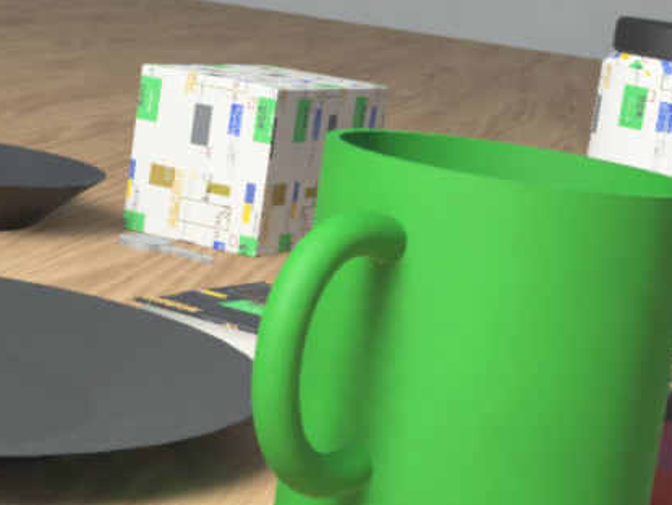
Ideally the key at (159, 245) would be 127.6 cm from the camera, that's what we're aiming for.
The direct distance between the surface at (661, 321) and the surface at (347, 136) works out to 8.9 cm.
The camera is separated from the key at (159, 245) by 79 cm.
